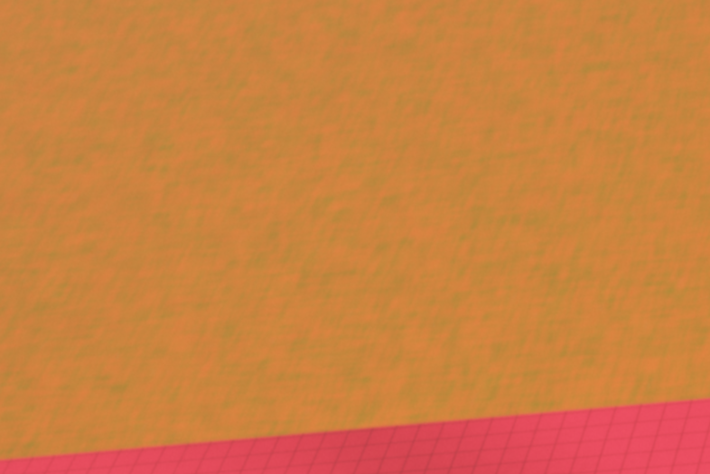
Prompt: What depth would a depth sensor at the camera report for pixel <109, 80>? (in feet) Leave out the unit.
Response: 11.7

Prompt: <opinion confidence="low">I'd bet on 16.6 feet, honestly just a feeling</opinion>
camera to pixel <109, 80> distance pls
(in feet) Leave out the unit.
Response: 11.7

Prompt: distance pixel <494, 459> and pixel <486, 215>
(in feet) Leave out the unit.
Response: 5.7

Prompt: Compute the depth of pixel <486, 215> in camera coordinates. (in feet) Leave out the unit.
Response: 10

